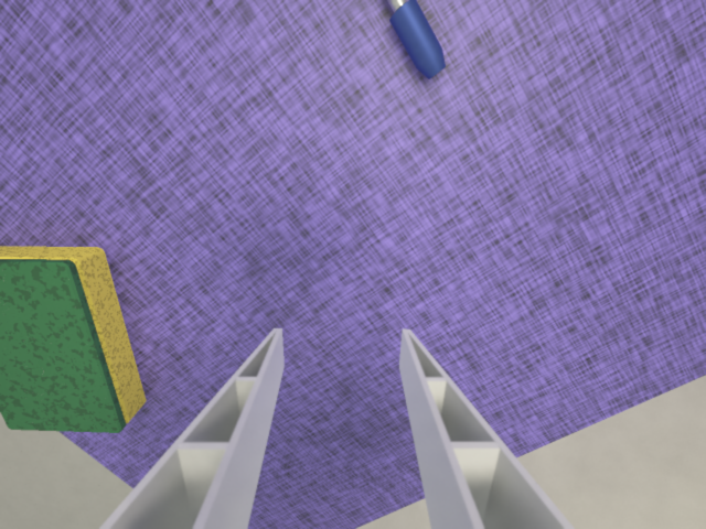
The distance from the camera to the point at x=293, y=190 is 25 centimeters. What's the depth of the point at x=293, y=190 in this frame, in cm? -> 25 centimeters
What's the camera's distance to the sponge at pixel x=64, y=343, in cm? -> ~26.1 centimeters
